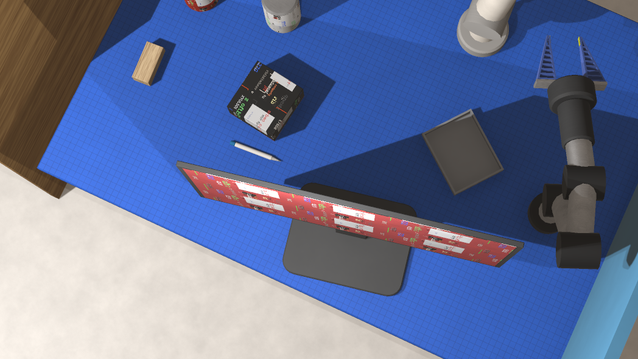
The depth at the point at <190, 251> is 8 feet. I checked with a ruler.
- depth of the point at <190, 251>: 8 feet
